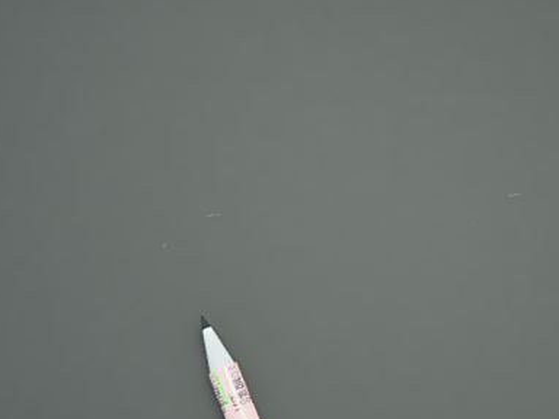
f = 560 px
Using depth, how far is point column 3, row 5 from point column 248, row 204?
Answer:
22.5 centimetres
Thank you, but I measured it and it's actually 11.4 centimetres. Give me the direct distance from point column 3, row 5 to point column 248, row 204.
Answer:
11.4 centimetres
